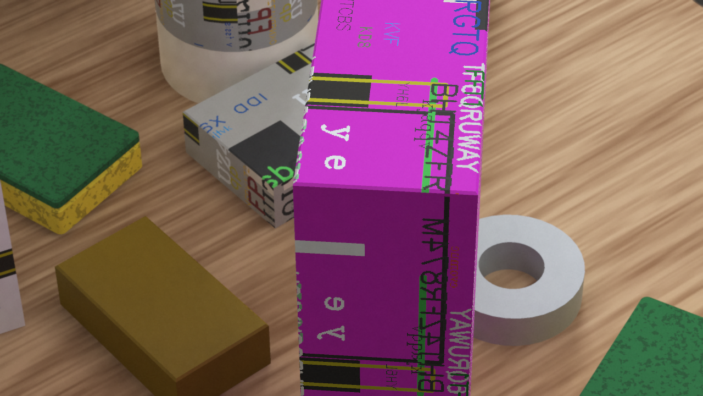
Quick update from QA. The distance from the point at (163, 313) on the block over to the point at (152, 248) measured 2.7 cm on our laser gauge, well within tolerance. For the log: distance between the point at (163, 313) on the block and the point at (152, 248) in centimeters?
Straight line: 2.7 cm.
